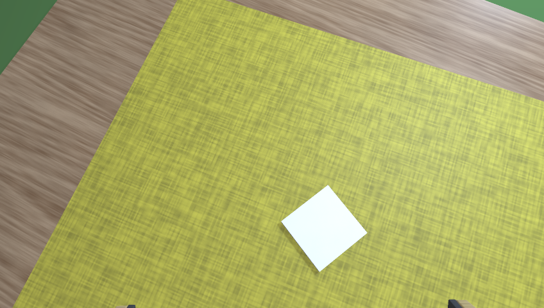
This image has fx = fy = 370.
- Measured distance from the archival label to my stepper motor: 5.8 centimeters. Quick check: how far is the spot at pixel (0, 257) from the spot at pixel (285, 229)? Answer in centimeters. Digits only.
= 29.5
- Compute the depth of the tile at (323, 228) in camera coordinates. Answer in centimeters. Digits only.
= 37.6
